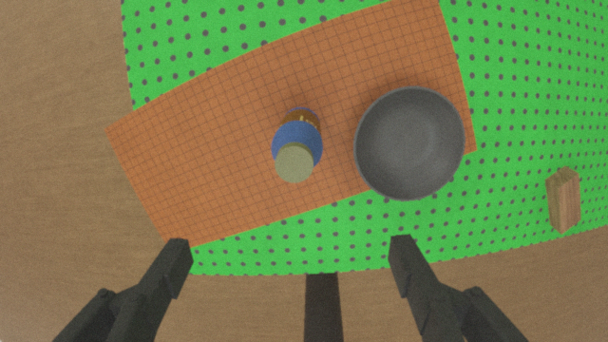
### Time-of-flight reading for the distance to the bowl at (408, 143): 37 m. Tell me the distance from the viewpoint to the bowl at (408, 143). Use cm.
About 36.8 cm, going by the photo. Is 37 m a typo?

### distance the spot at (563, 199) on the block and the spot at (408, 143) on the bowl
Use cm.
around 28.6 cm

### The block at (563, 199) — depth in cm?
around 35.5 cm

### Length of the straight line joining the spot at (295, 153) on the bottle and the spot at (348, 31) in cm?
around 18.6 cm

